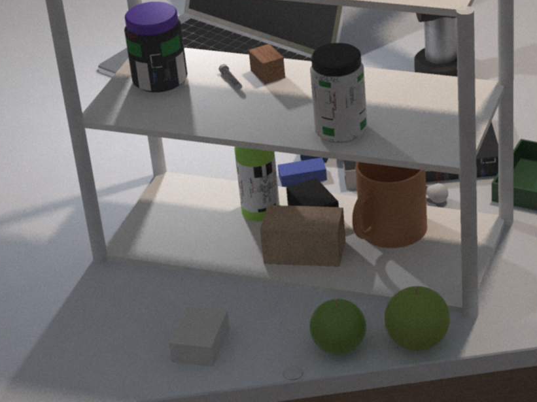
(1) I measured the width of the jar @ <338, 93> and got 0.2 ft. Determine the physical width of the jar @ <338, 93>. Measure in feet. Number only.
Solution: 0.2
